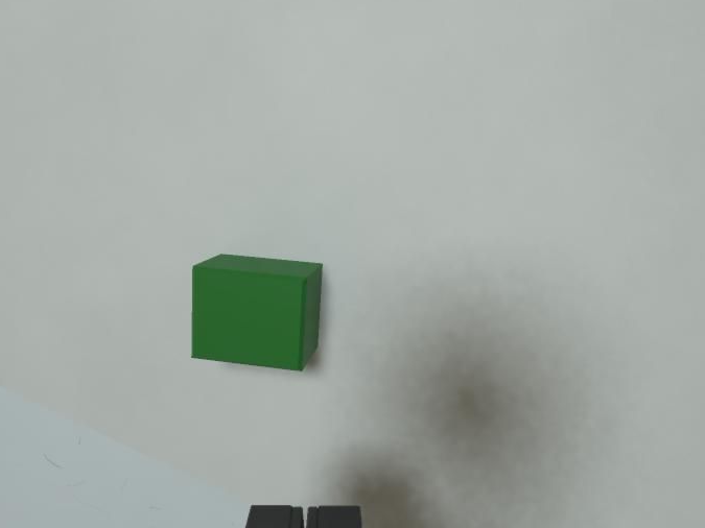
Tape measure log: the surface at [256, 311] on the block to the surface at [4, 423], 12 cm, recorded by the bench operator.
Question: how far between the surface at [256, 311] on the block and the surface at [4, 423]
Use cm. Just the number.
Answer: 12

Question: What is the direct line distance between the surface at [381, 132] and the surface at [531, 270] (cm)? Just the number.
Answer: 6

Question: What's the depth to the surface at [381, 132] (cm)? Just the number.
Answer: 16.2

